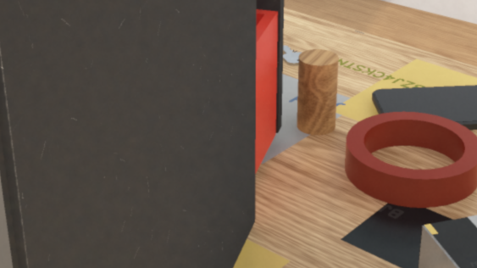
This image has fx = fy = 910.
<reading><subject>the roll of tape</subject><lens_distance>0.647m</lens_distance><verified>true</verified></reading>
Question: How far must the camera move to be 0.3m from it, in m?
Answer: 0.347

